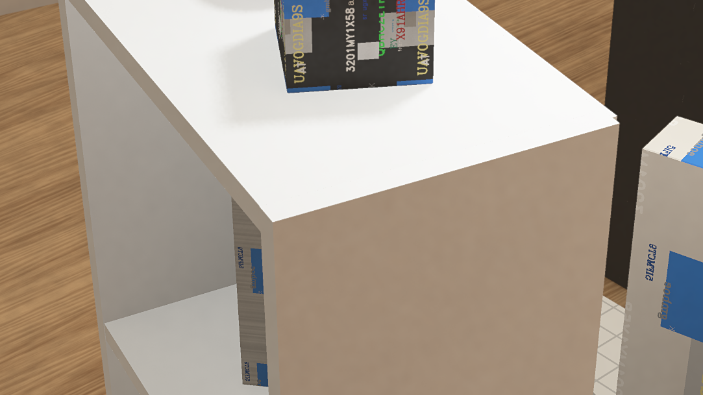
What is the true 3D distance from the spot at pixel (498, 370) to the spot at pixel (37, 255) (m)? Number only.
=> 2.27
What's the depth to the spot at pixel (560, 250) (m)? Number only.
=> 0.785
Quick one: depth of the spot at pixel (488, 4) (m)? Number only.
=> 3.856
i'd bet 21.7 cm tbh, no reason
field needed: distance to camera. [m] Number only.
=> 3.856
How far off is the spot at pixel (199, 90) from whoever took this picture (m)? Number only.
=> 0.792
